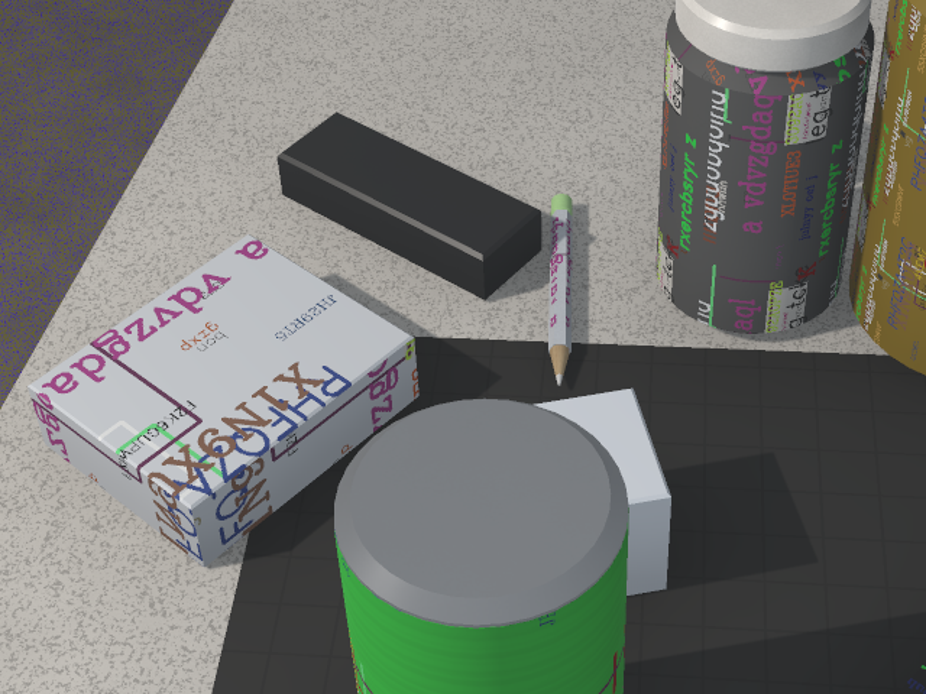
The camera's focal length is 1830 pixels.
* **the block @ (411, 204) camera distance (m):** 0.635
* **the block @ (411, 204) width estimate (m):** 0.036
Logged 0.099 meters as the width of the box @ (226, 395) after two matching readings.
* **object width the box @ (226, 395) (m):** 0.099
